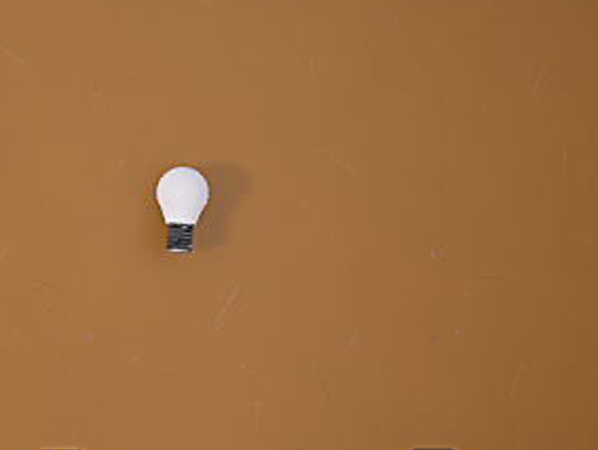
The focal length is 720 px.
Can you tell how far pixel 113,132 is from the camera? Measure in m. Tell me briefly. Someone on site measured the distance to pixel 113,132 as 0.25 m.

The camera is 0.25 m from pixel 113,132.

